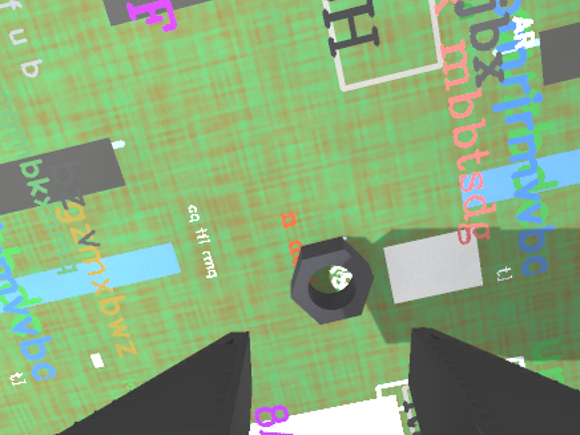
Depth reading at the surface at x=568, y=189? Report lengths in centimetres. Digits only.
19.2
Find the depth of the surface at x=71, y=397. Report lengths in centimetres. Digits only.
21.8
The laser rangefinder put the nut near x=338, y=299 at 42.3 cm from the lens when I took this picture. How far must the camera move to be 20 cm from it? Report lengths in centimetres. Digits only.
22.3
